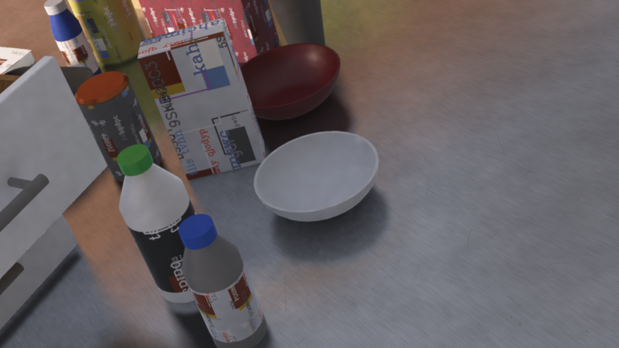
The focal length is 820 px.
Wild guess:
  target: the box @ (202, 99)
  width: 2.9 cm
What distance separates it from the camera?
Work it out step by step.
Real size ≈ 9.8 cm
Opposite edges: (161, 114), (245, 87)
Size in the image = √((245 − 161)² + (114 − 87)²) = 88 px
Distance from the camera = focal length × real size ÷ size in the image = 820 × 9.8 ÷ 88 = 91.3 cm
